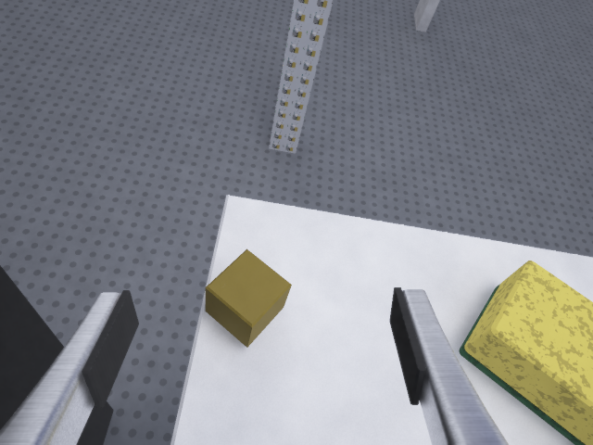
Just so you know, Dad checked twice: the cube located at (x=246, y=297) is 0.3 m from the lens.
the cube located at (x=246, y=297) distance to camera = 0.3 m
